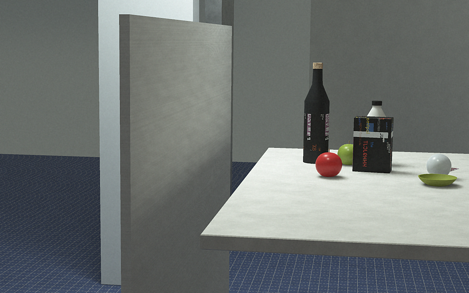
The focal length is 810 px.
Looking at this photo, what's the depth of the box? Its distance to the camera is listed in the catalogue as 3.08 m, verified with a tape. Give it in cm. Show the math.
Depth = 308.0 cm (given)
So the depth is 308.0 cm.
